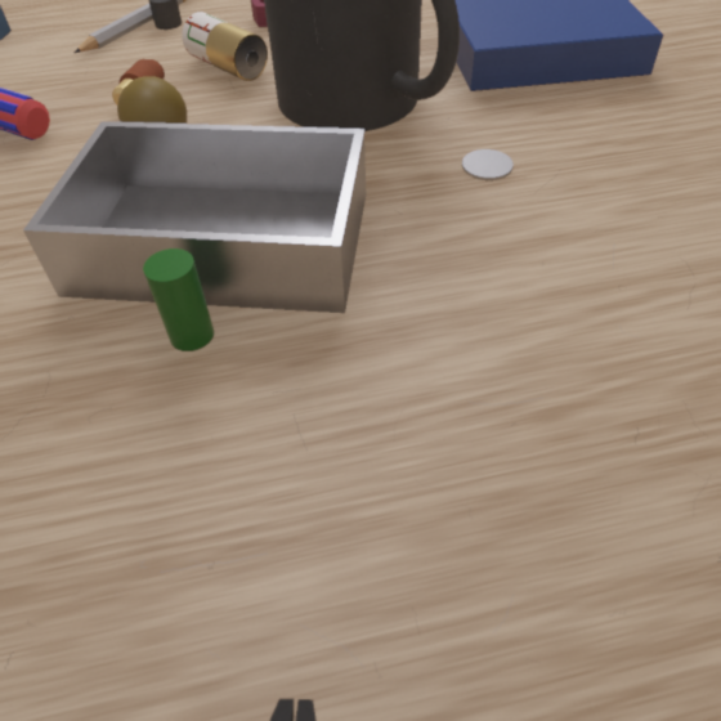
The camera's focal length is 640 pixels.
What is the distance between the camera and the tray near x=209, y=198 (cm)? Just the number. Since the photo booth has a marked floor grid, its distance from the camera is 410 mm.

41

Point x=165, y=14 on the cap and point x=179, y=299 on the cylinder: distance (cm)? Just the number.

40.9

